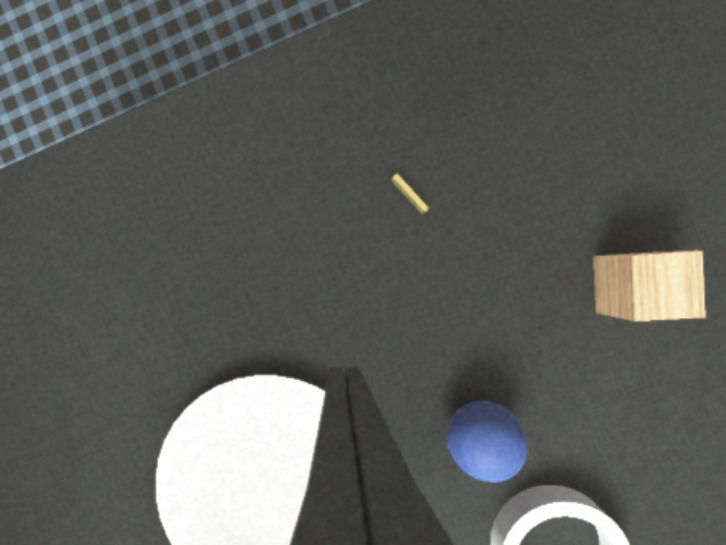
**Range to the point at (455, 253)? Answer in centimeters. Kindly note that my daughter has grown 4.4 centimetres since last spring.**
approximately 34 centimetres

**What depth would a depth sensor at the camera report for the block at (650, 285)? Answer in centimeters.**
approximately 30 centimetres

